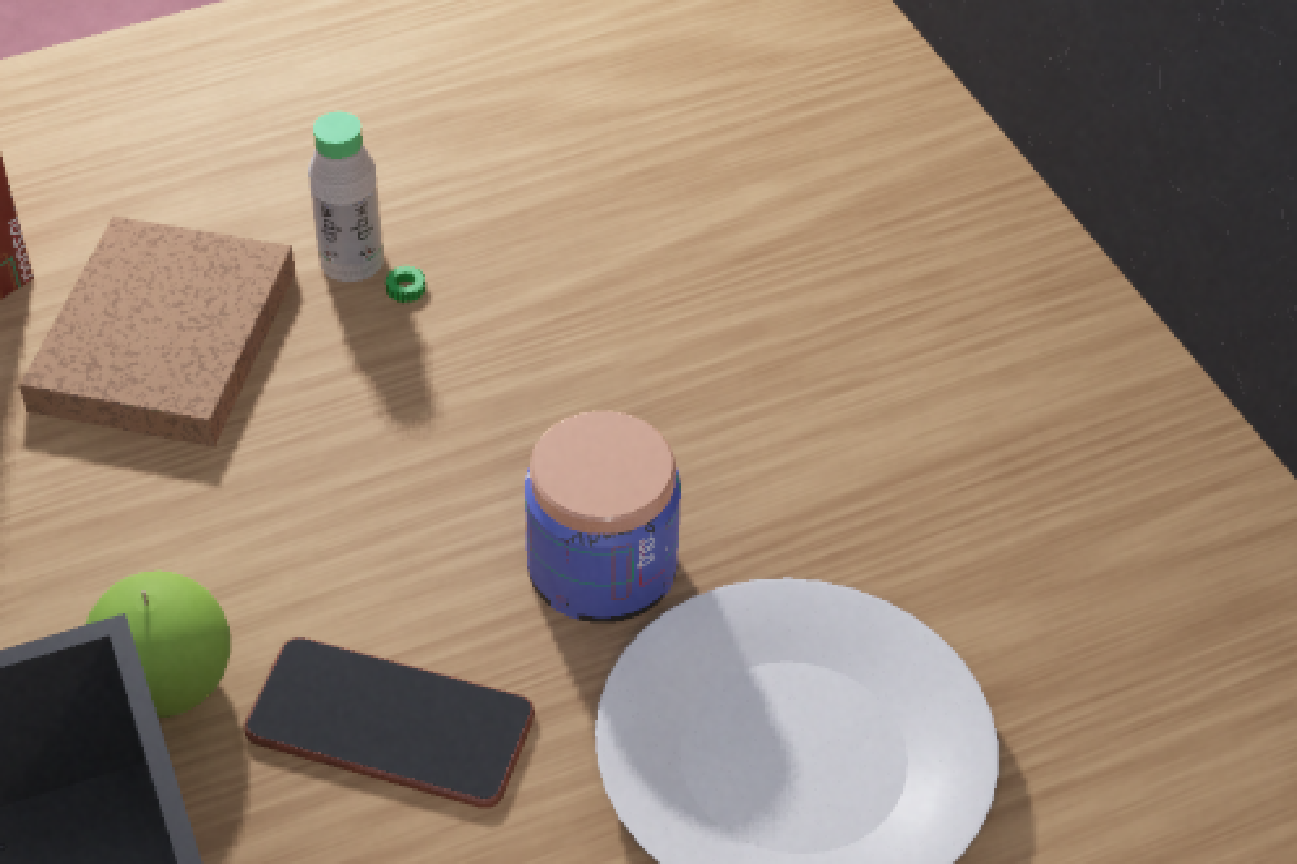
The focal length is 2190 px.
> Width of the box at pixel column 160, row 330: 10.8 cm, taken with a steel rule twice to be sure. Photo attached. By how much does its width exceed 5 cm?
5.8 cm.
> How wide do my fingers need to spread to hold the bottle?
3.4 cm.
